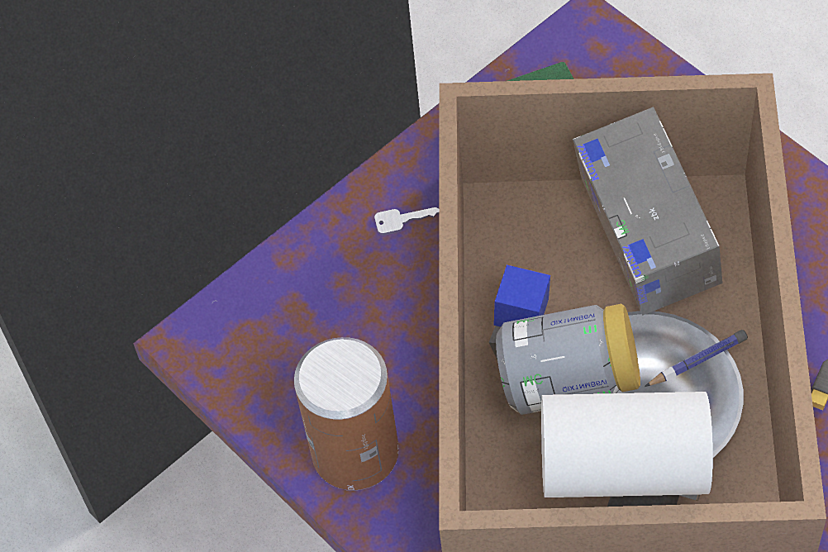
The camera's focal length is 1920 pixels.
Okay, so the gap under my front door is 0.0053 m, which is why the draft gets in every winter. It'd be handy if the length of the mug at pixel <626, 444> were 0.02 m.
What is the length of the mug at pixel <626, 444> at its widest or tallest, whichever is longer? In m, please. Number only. 0.11
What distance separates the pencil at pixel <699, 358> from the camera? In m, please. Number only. 1.44
